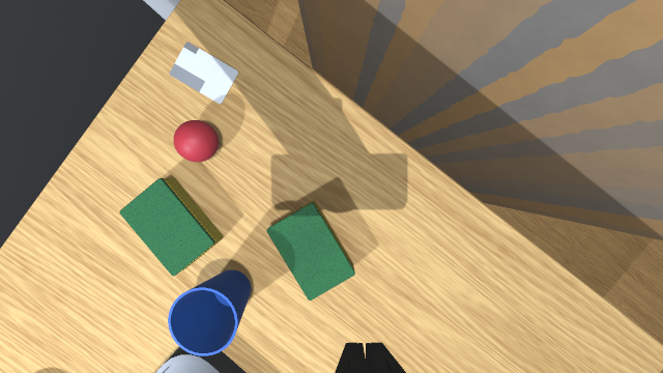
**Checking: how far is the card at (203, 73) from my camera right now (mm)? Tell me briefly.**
Somewhere near 446 mm.

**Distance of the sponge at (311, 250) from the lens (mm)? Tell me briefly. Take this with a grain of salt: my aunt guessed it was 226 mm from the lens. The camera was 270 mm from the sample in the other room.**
Approximately 419 mm.

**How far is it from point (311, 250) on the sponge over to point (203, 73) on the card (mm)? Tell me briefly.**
Looks like 295 mm.

